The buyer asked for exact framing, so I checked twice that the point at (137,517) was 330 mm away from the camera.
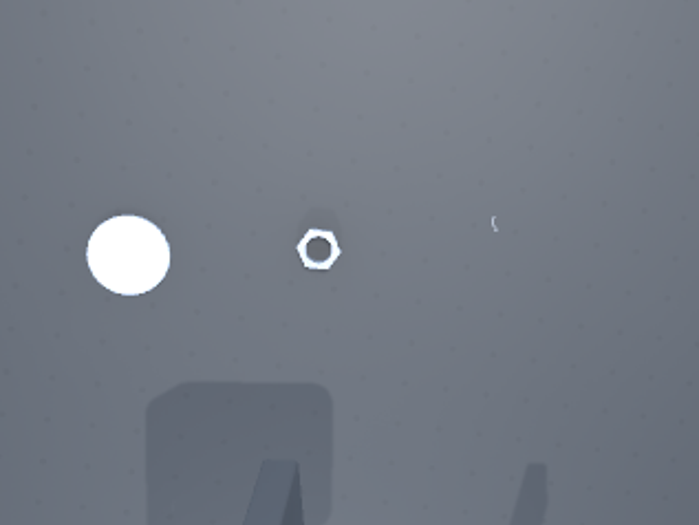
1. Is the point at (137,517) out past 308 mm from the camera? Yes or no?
yes
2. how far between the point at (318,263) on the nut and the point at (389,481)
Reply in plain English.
The straight-line distance between the point at (318,263) on the nut and the point at (389,481) is 76 mm.
